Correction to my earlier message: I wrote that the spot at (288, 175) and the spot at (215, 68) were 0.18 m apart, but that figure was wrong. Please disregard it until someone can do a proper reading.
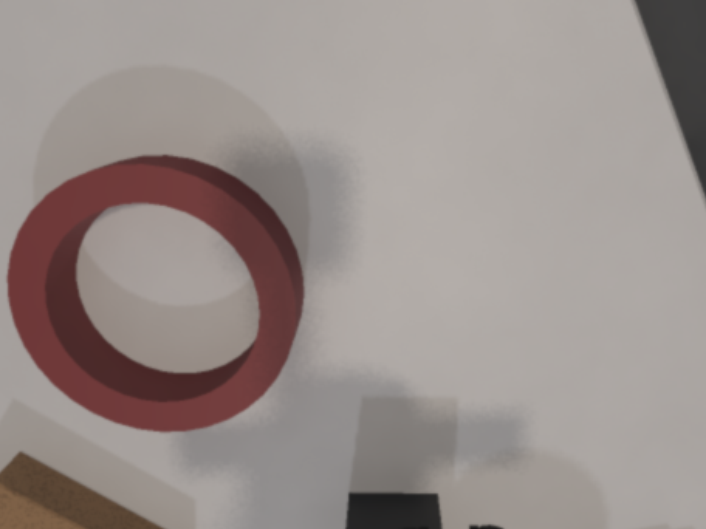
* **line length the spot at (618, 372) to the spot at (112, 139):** 0.217 m
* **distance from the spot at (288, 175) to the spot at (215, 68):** 0.044 m
